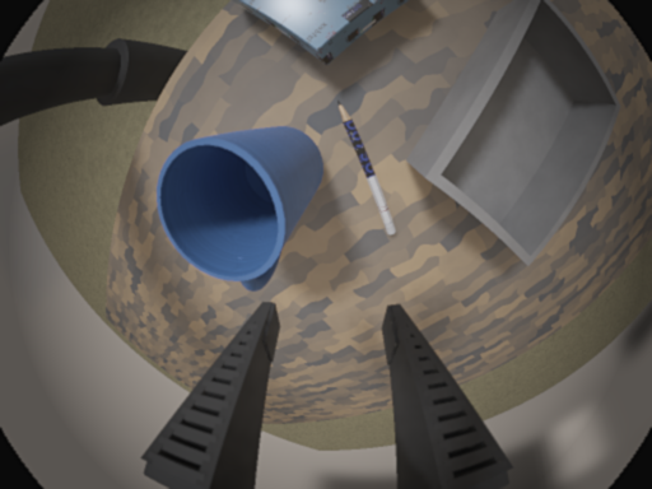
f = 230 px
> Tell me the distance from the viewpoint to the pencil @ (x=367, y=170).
18.2 centimetres.
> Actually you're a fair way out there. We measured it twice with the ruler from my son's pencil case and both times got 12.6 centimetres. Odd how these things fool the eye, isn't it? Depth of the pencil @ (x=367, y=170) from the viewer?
12.6 centimetres.
